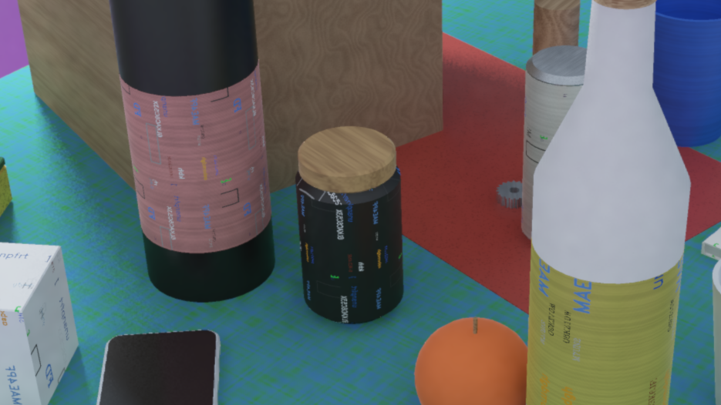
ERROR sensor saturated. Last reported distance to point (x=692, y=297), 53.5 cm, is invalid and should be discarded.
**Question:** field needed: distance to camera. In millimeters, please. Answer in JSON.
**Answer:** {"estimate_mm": 922}

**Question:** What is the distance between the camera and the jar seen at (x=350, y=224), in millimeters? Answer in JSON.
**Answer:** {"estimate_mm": 862}

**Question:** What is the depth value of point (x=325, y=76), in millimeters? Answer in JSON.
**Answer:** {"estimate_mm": 1029}

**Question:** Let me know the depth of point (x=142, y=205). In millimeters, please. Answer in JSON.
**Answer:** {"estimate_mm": 920}

